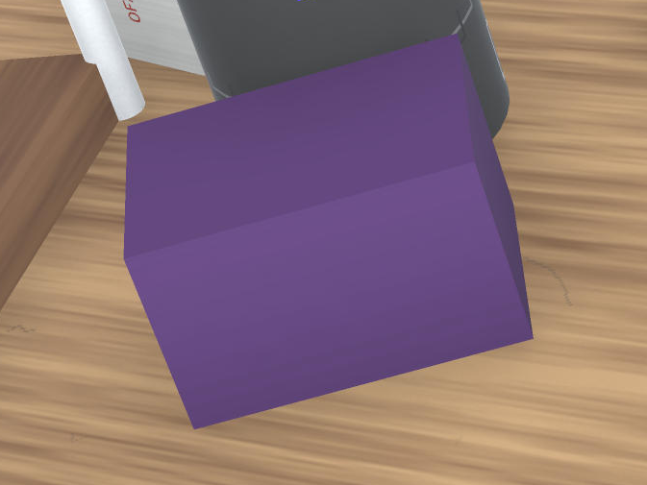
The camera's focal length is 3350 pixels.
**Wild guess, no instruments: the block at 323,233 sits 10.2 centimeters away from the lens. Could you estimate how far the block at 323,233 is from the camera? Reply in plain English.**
Roughly 64 centimeters.

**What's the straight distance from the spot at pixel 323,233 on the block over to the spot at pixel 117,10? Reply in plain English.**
It's about 16.2 centimeters.

